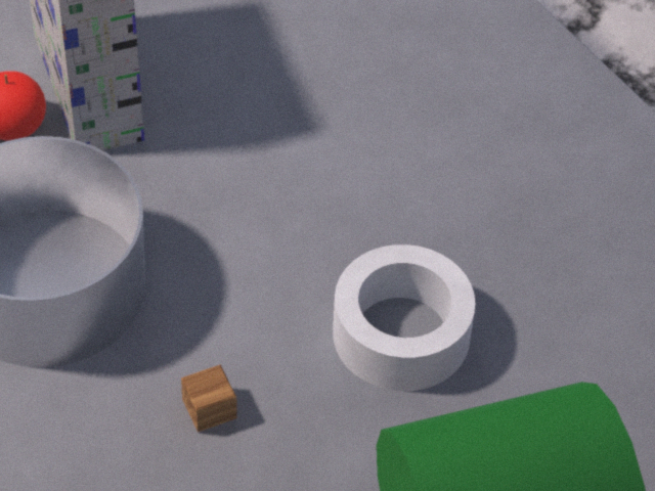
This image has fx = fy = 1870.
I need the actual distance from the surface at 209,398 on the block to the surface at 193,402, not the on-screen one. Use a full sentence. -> From the surface at 209,398 on the block to the surface at 193,402 it is 1.2 cm.
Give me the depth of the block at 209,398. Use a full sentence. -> The distance between the lens and the block at 209,398 is 146.7 cm.
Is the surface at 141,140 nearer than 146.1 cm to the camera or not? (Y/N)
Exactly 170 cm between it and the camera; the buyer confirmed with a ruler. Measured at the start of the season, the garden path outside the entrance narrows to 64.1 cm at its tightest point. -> N
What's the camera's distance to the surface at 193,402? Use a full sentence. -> Seen from the camera, the surface at 193,402 lies at a depth of 148.7 cm.
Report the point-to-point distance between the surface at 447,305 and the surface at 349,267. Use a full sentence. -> Going straight from the surface at 447,305 to the surface at 349,267 covers 8.8 cm.
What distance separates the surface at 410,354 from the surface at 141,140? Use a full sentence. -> Going straight from the surface at 410,354 to the surface at 141,140 covers 35.8 cm.
